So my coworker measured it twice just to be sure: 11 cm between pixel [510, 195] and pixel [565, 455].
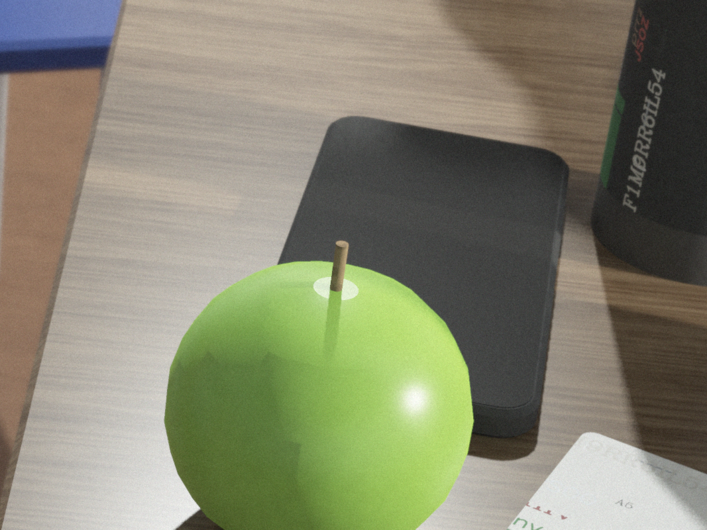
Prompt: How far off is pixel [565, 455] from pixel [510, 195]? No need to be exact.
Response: 11 cm

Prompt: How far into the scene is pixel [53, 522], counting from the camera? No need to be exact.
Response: 43 cm

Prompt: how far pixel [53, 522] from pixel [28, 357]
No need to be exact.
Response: 171 cm

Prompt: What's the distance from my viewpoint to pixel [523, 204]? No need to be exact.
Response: 56 cm

